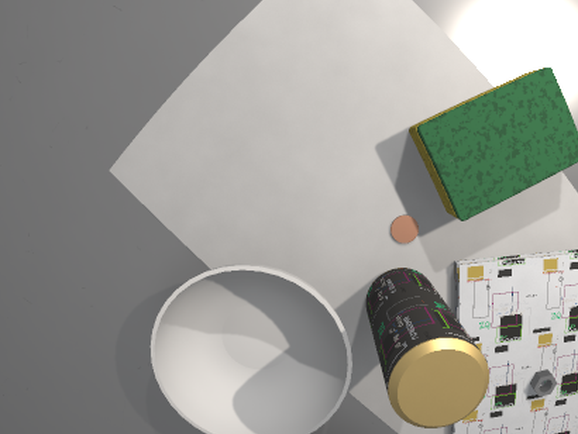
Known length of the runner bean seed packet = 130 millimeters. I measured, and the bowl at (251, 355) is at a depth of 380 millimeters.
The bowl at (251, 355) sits 380 millimeters from the camera.
